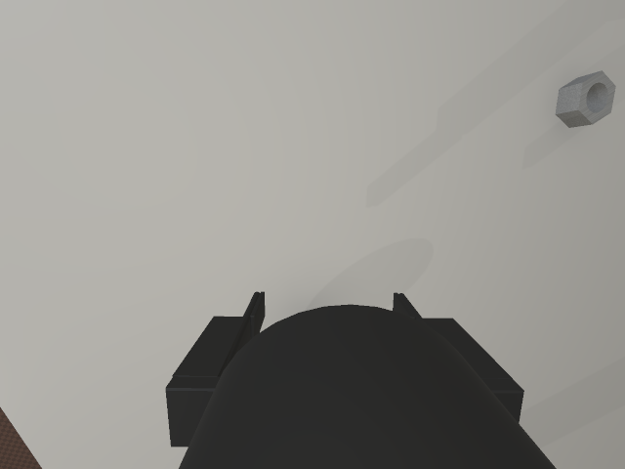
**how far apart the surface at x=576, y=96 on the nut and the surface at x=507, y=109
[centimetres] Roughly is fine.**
5 centimetres

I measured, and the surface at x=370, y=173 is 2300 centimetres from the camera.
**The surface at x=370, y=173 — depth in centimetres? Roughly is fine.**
It looks closer to 21 centimetres, so I'd double-check that 2300 centimetres.

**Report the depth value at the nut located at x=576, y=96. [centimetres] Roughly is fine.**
22 centimetres

